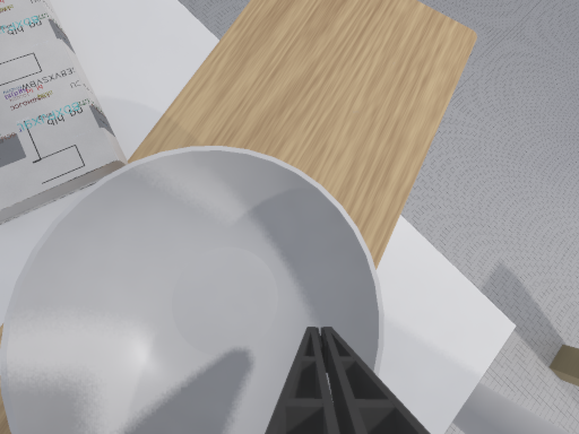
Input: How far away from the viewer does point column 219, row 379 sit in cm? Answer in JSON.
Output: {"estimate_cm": 16.3}
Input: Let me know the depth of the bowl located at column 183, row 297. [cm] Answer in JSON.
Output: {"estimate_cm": 17.3}
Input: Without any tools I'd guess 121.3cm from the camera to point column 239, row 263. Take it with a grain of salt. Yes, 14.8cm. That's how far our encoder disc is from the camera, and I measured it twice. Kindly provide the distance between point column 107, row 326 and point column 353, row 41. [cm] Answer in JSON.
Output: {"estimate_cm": 31.9}
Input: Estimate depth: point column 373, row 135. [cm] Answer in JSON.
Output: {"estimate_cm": 21.9}
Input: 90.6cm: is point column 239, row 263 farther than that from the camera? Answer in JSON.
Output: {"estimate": false}
